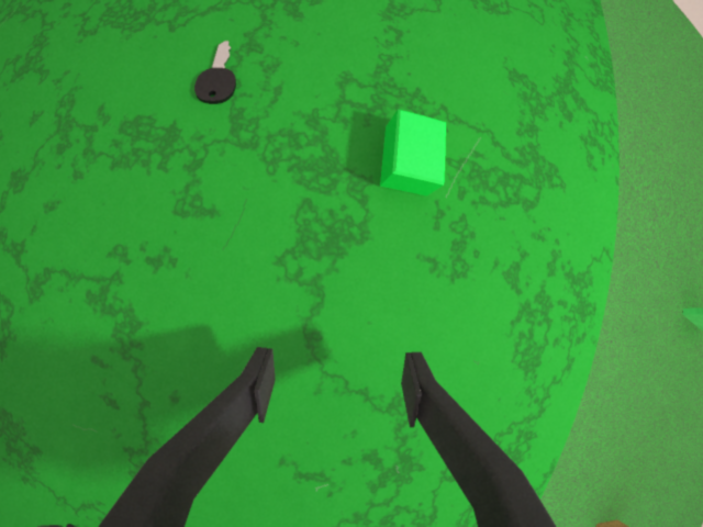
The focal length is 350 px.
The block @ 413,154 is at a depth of 6.1in.
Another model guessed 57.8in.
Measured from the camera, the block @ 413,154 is 6.1in away.
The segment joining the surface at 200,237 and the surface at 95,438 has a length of 4.8in.
